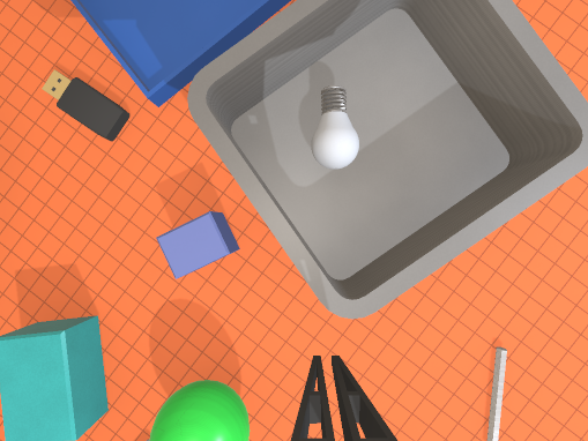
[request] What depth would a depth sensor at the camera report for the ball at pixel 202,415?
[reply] 13 cm
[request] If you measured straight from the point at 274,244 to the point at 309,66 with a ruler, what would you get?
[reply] 9.2 cm
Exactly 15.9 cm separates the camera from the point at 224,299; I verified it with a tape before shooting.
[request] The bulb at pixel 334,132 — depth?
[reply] 13.4 cm
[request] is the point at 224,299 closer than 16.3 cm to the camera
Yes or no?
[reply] yes
